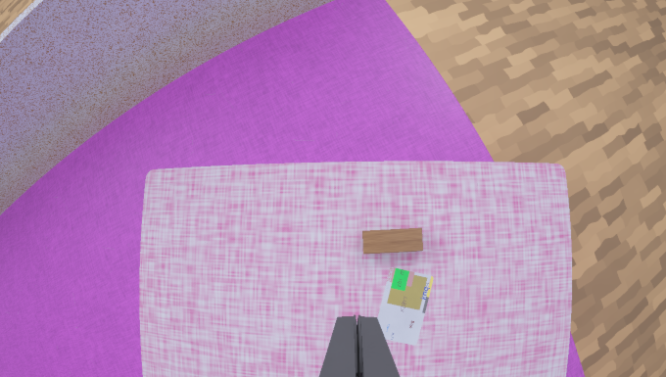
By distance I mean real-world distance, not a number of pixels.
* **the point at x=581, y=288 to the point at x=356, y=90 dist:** 1.252m
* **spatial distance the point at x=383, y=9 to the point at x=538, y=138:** 1.062m
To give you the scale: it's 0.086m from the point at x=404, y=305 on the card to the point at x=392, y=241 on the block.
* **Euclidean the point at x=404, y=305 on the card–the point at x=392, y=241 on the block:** 0.086m
